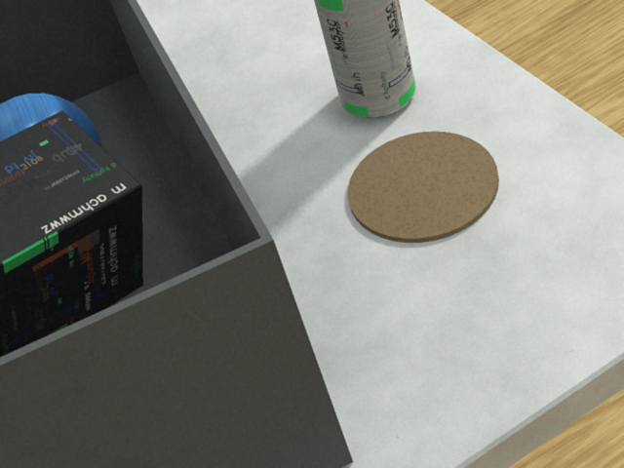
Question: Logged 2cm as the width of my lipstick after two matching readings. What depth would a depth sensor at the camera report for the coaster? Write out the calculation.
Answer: Actual size ≈ 9.4 cm
Edges: (348, 199), (497, 174)
Size in pixels = √((497 − 348)² + (199 − 174)²) = 151 px
Focal length ≈ 1100 px
Distance from the camera = focal length × actual size ÷ size in pixels = 1100 × 9.4 ÷ 151 = 68.5 cm
